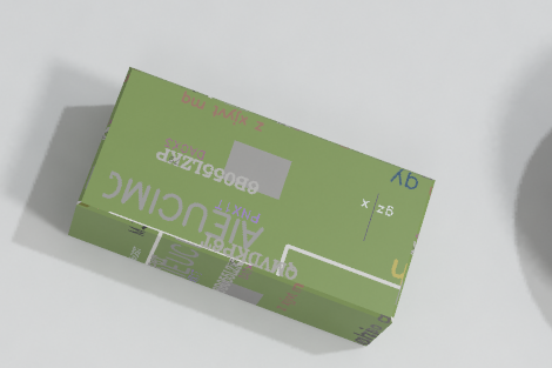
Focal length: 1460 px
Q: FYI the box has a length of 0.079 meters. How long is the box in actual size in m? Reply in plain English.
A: The true length of the box, not its pixel size, is 0.079 meters.
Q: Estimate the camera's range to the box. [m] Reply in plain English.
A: The camera is separated from the box by 0.348 meters.
